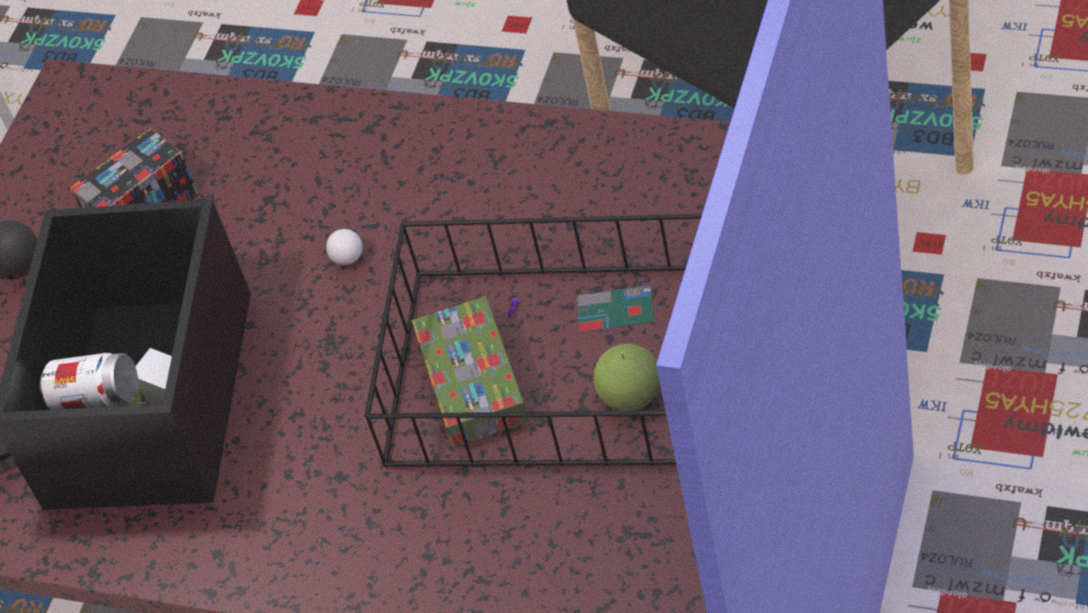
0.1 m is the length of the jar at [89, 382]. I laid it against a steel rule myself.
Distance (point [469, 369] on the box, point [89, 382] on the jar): 0.4 m.
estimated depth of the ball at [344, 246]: 2.6 m.
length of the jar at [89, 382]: 0.1 m.
